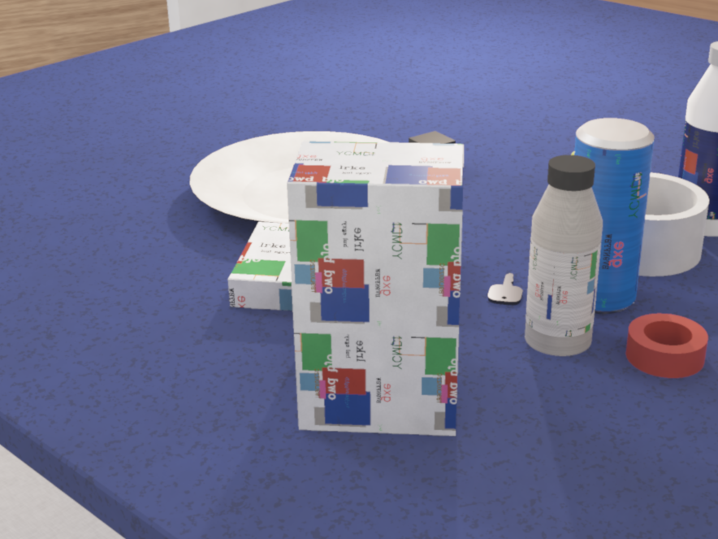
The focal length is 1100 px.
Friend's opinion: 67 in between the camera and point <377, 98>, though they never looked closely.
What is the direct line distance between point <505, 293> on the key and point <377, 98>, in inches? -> 18.2
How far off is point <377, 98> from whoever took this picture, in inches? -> 48.3
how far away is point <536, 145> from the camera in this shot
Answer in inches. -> 43.1
